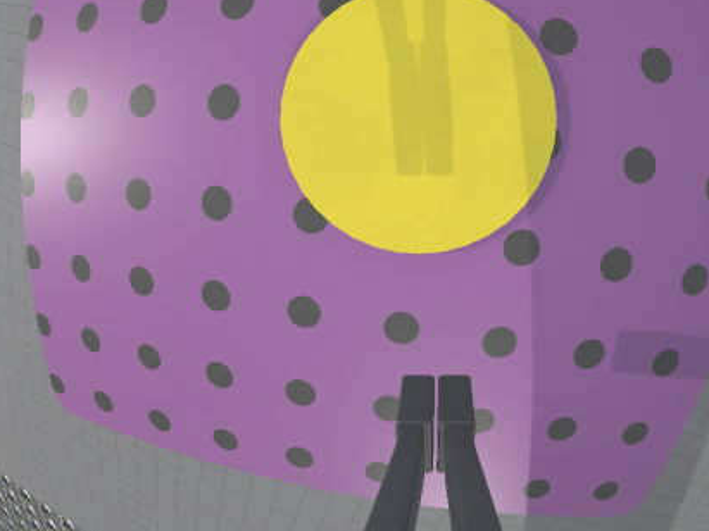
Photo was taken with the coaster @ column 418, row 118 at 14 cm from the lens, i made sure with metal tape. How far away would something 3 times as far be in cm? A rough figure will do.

42 cm

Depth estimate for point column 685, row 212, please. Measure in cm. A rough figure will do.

Approx. 13 cm

